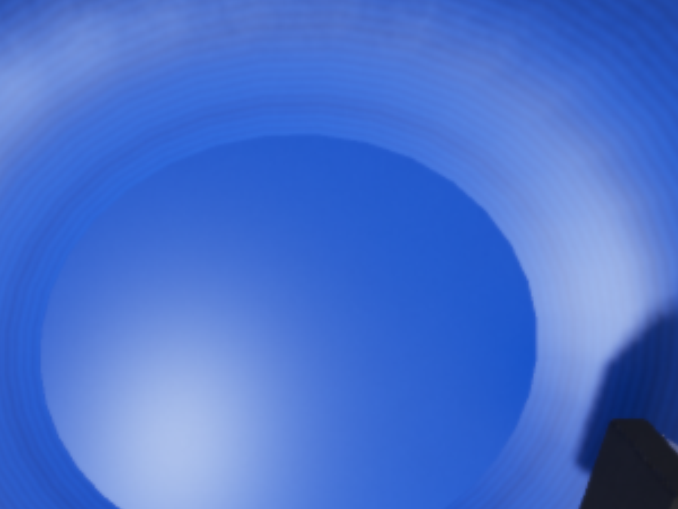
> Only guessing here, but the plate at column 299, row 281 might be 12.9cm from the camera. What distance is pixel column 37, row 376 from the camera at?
approximately 10cm
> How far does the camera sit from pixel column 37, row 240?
approximately 8.9cm
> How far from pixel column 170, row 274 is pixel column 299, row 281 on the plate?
approximately 2.1cm
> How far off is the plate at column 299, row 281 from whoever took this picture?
approximately 10.1cm
